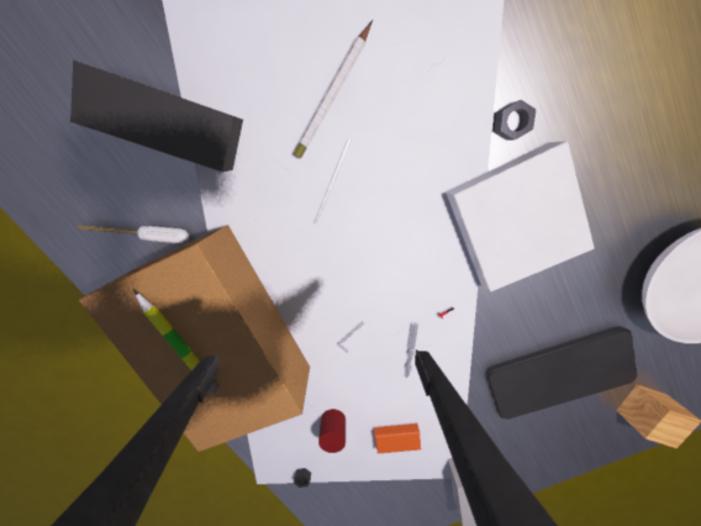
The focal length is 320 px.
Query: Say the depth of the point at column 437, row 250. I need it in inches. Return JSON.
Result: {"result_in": 12.1}
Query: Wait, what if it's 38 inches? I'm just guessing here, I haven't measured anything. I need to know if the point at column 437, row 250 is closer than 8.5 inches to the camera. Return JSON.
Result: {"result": false}
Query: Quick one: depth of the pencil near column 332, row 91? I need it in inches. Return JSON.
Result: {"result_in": 10.1}
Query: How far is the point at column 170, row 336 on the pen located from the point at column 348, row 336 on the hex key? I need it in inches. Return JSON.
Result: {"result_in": 6.4}
